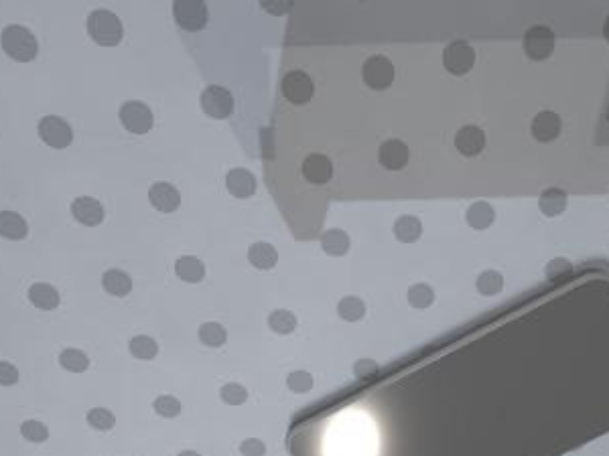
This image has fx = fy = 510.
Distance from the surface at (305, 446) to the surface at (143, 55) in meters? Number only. 0.157
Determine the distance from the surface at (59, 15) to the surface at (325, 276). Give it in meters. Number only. 0.12
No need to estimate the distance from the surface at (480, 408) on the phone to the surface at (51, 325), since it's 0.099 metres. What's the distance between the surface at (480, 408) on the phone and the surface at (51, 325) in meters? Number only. 0.099
